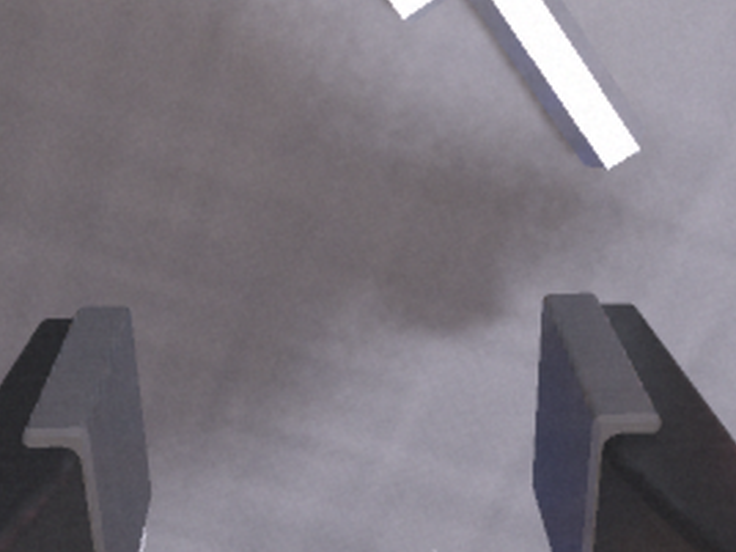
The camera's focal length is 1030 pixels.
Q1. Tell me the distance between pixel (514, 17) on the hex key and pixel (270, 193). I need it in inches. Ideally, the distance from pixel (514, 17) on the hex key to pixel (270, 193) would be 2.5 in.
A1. The straight-line distance between pixel (514, 17) on the hex key and pixel (270, 193) is 1.5 in.

